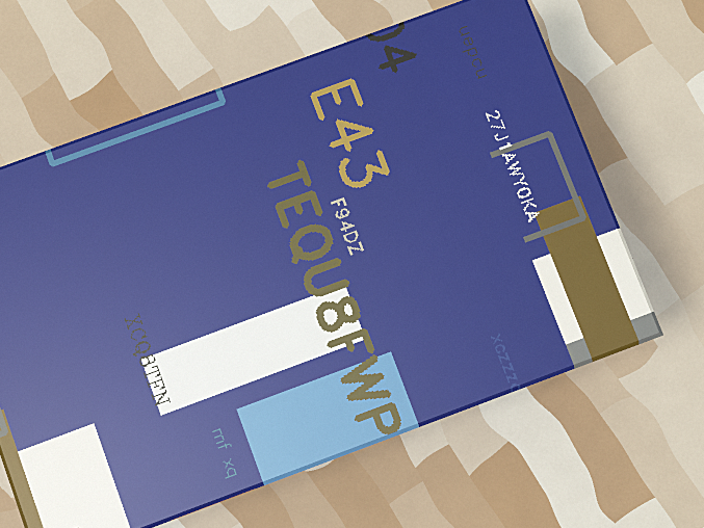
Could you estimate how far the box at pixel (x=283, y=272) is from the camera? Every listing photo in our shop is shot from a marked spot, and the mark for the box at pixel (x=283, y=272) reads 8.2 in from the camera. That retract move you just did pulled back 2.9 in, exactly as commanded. 8.2 in.
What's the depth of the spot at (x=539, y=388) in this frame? 10.1 in.
